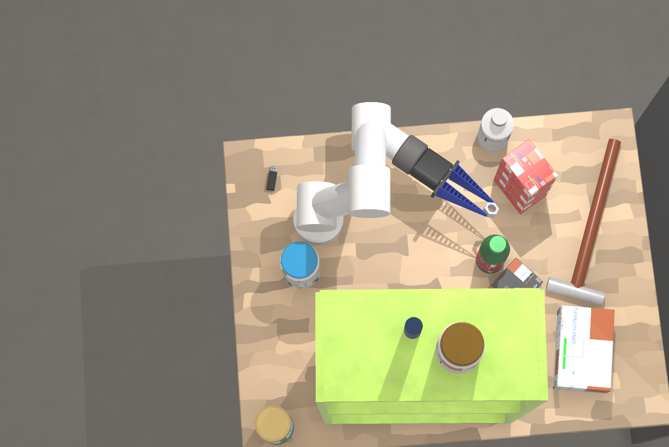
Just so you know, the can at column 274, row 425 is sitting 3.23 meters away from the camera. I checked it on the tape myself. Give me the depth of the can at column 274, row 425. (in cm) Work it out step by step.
Depth: about 323.0 cm (as stated)
No estimate is needed, so the answer is 323.0 cm.
